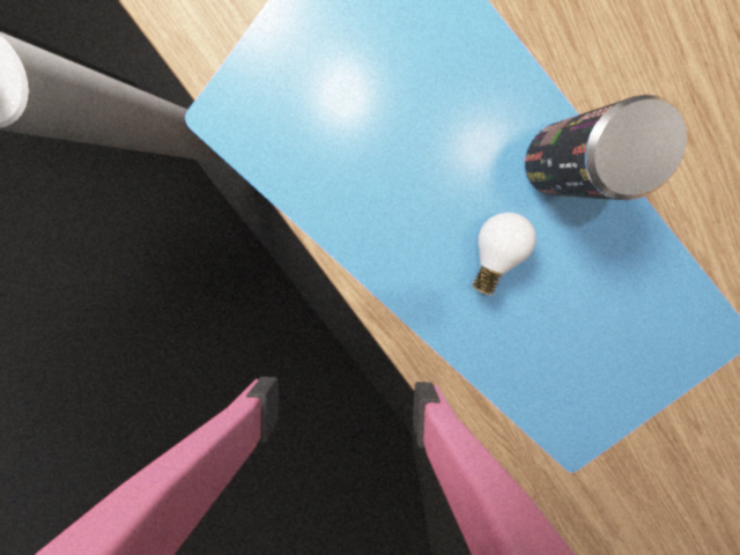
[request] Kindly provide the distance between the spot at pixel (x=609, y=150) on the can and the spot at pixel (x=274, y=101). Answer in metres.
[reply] 0.299
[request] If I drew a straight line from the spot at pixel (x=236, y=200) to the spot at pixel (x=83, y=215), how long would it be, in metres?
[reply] 0.61
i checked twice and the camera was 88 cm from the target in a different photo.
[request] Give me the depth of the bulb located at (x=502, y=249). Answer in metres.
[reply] 0.323
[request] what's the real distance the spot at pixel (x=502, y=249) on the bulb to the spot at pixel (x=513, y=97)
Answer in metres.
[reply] 0.154
